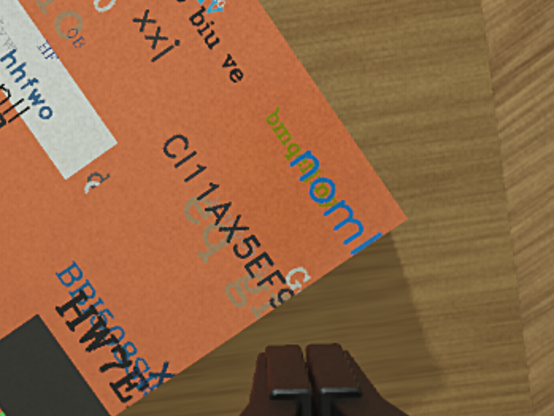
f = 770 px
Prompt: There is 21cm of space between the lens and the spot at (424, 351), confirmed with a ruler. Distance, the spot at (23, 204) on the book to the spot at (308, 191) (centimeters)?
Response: 7

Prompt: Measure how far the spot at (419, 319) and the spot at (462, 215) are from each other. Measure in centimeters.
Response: 3

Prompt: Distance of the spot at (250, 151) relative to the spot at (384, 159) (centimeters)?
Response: 4

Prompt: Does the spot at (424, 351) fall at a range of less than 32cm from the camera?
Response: Yes

